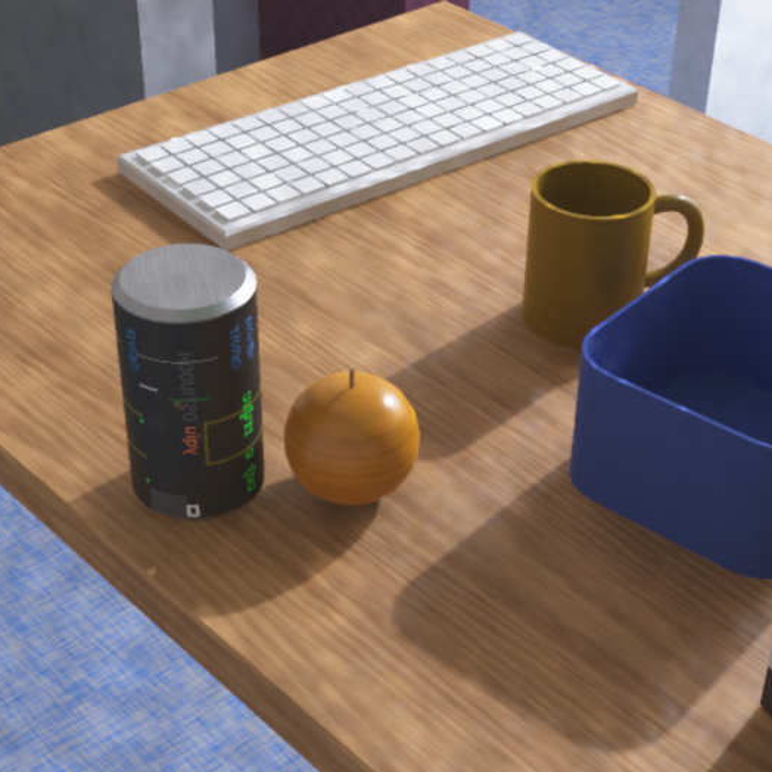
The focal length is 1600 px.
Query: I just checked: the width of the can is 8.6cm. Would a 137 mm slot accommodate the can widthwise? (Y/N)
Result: Y
